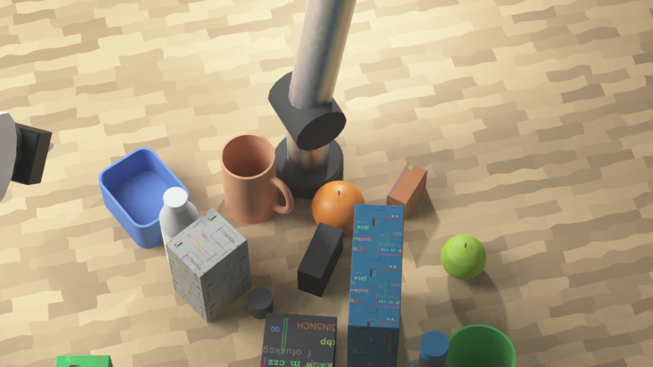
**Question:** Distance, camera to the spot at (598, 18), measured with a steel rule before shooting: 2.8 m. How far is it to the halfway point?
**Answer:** That comes to 1.4 m.

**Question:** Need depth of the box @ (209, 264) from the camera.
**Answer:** The depth is 2.32 m.

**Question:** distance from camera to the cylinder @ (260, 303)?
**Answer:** The camera is 2.42 m from the cylinder @ (260, 303).

